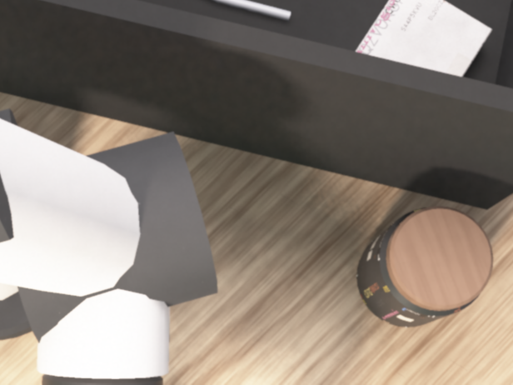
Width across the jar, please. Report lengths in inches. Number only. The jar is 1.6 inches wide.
1.6
